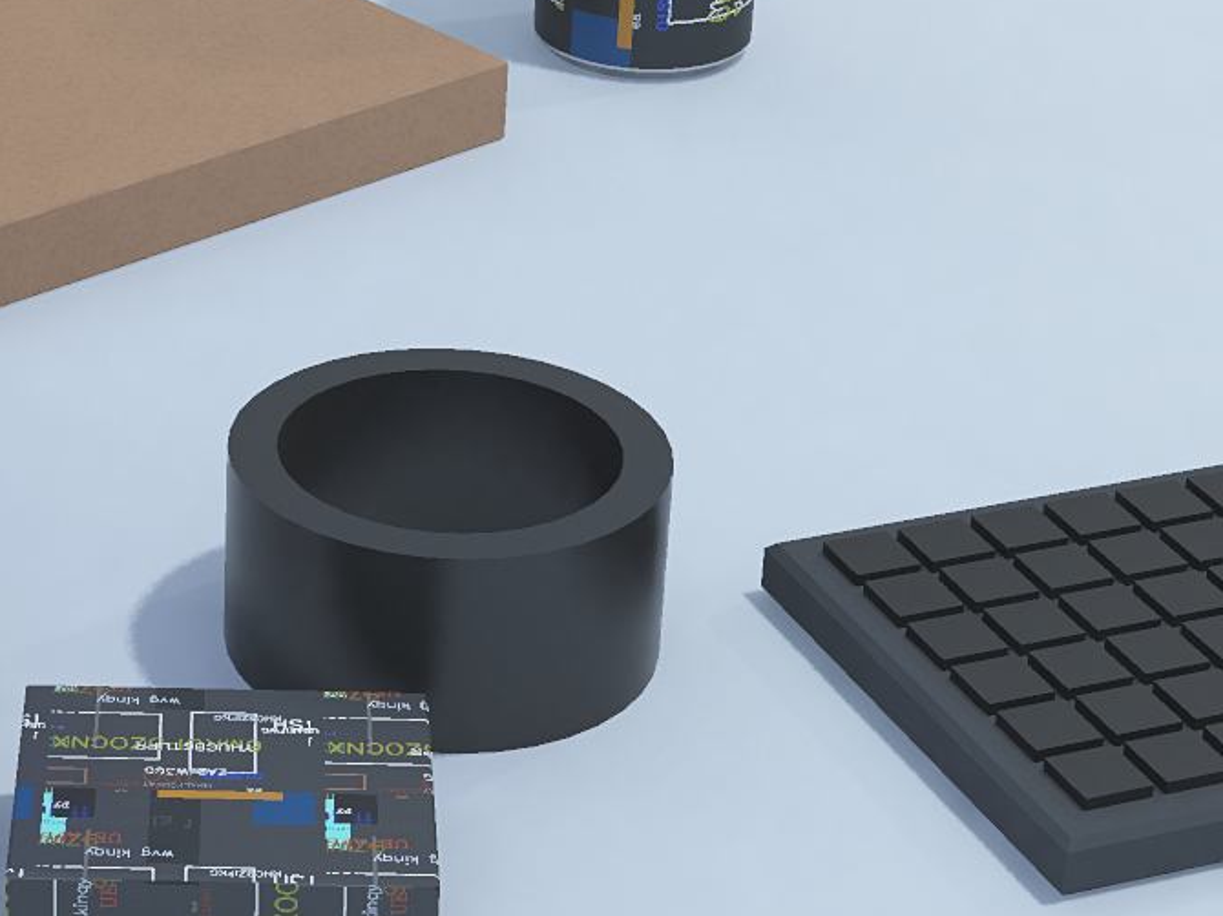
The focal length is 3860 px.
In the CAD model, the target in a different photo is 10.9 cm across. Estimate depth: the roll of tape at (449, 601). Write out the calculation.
True size ≈ 9.5 cm
Endpoints: (225, 546), (665, 555)
Size in the image = √((665 - 225)² + (555 - 546)²) = 440 px
Depth = focal length × true size / size in the image = 3860 × 9.5 / 440 = 83.3 cm
